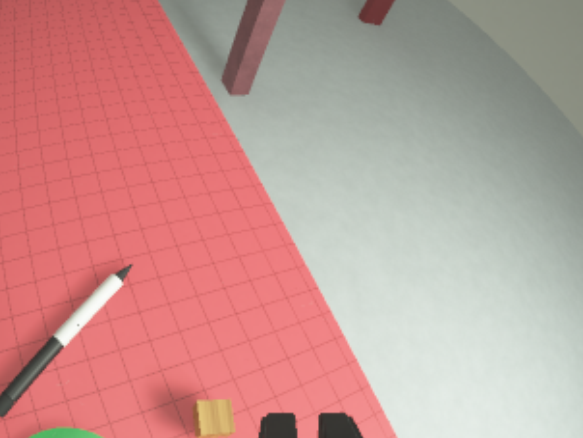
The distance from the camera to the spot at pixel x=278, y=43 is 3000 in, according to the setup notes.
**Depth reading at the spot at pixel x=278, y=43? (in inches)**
That 3000 in doesn't fit this picture. I'd estimate 77.9 in.

